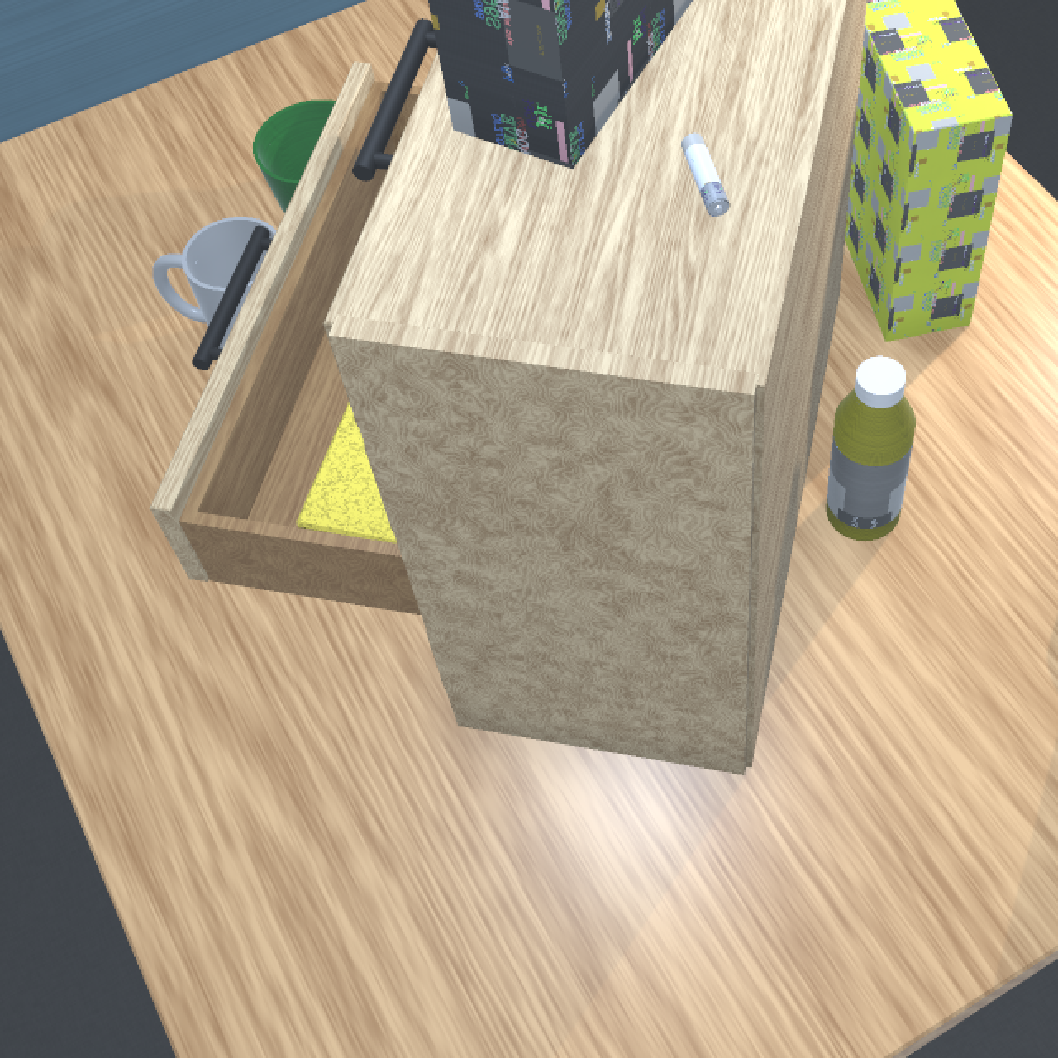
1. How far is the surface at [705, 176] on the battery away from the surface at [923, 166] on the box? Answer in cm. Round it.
34 cm
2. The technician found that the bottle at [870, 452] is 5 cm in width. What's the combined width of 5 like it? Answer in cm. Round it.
25 cm
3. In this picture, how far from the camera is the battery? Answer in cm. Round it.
71 cm
